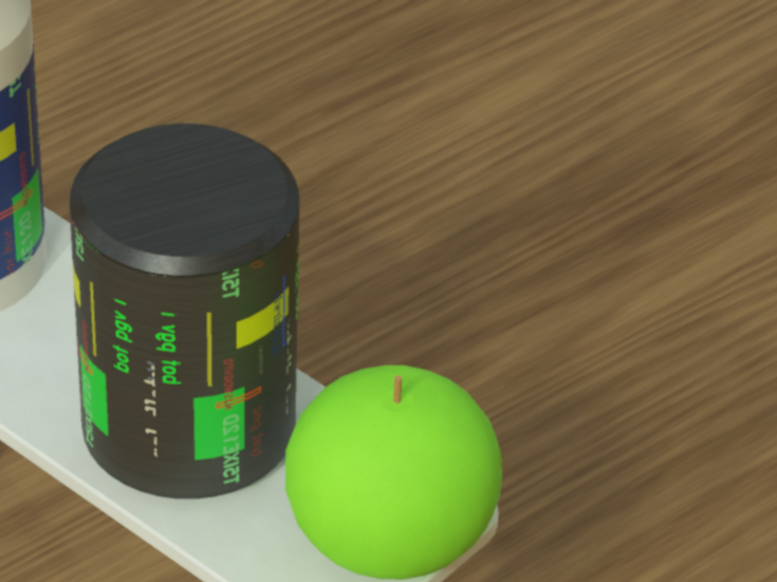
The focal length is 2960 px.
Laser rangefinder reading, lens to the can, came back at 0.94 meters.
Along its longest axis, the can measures 0.13 meters.
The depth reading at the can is 0.94 meters.
